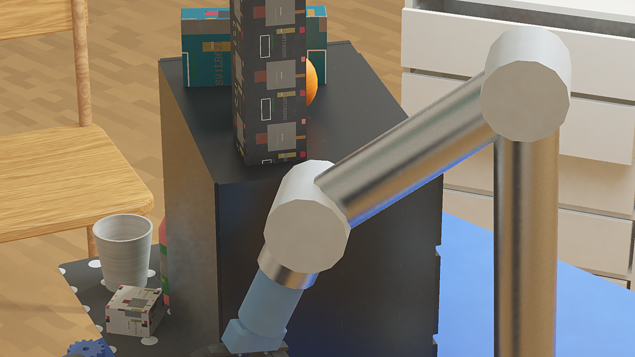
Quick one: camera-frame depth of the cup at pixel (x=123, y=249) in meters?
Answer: 2.28 meters.
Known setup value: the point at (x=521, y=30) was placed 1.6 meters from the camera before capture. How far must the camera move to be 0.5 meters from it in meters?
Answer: 1.1 meters.
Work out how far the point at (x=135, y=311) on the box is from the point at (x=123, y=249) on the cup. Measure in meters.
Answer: 0.11 meters.
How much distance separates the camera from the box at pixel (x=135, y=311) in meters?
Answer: 2.2 meters.
